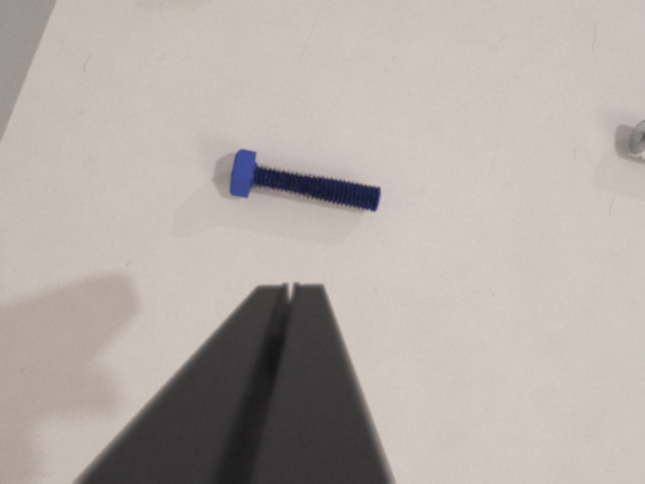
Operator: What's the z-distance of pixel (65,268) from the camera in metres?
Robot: Pixel (65,268) sits about 0.217 metres away.
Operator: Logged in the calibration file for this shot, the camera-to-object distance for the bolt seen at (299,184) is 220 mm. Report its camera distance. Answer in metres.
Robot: I'll go with the given 0.22 metres.
